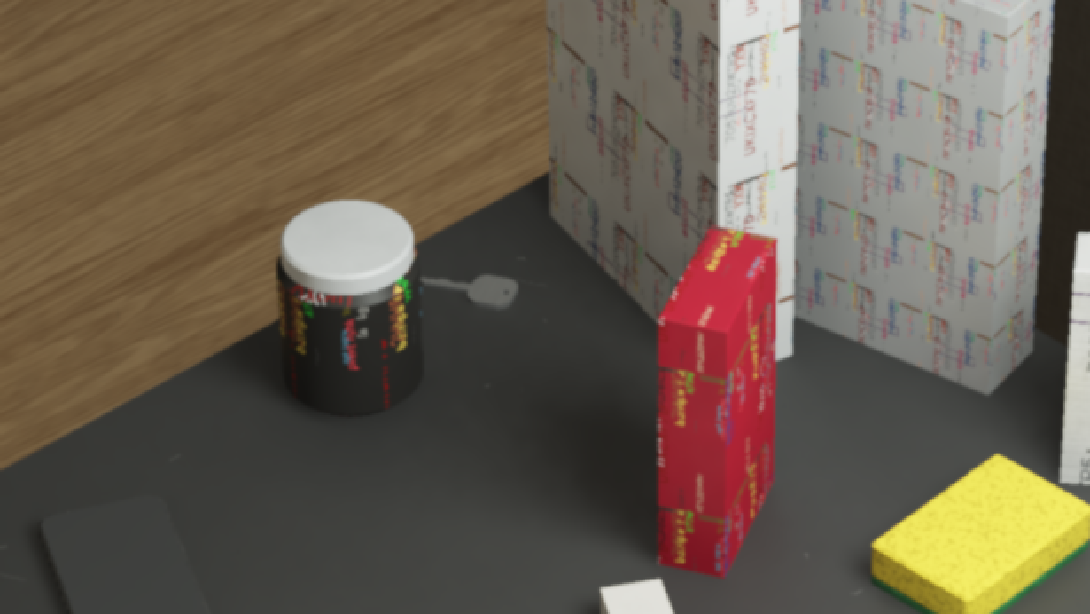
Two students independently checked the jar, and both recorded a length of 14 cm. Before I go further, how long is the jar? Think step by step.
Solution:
True span = 14.0 cm (as stated)
So the length is 14.0 cm.
